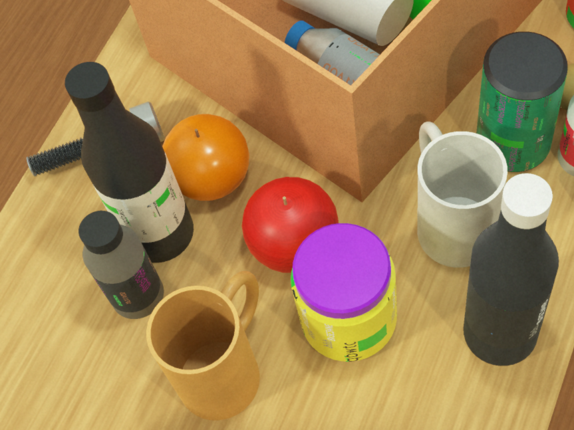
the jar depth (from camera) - 75.6 centimeters.
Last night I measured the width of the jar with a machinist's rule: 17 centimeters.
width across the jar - 17 centimeters.
